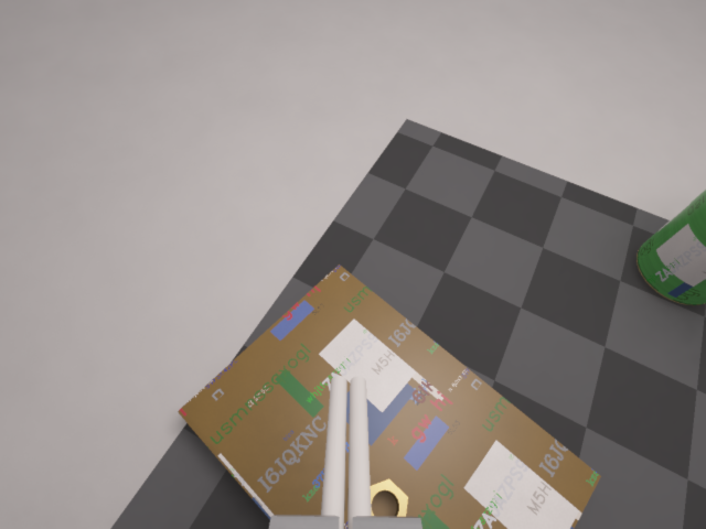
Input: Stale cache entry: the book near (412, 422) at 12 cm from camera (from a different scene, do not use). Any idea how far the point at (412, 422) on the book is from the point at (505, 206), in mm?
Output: 180
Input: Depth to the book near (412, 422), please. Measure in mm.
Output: 216
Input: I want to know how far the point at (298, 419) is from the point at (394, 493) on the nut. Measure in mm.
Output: 59
